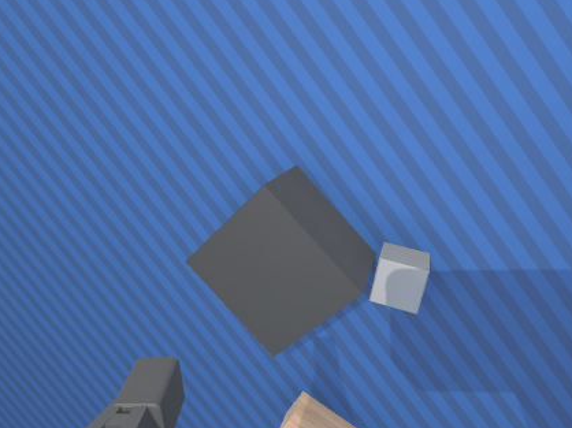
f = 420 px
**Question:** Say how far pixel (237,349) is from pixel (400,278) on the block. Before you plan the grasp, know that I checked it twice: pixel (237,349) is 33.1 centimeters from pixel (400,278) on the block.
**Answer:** 33.1 centimeters

